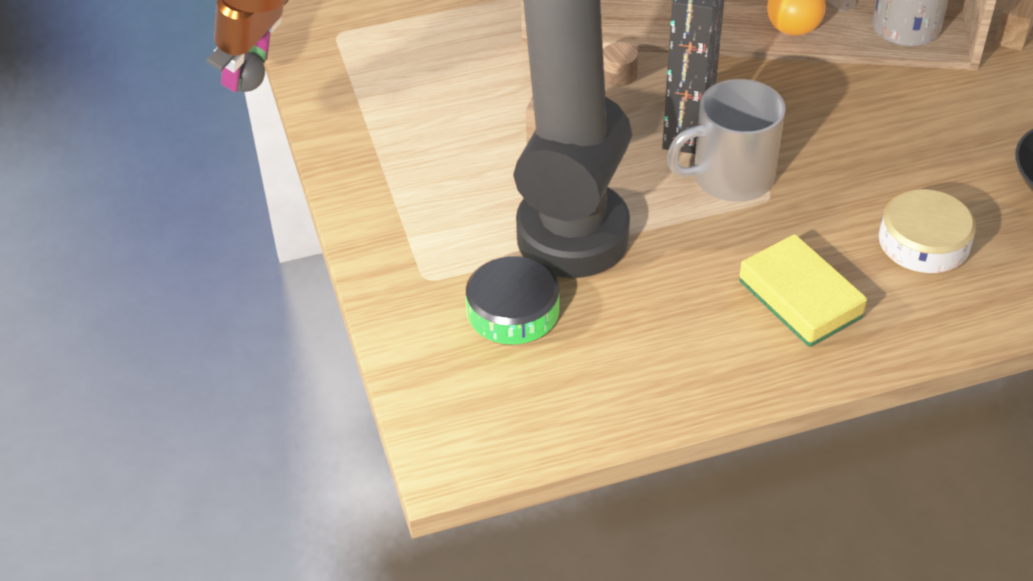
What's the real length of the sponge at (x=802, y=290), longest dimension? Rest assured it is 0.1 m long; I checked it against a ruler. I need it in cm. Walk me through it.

True span = 10.0 cm (as stated)
So the length is 10.0 cm.
